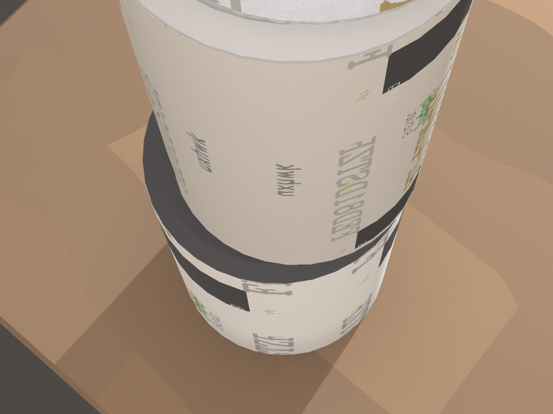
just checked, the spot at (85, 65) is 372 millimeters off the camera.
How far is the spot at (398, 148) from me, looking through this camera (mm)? 188mm
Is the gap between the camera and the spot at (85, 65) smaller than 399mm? yes
